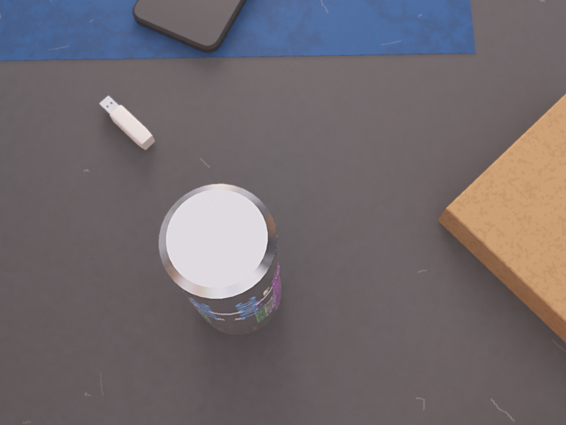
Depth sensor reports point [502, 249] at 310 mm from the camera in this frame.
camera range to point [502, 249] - 310 mm
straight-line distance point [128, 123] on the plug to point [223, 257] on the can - 140 mm
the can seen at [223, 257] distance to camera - 229 mm
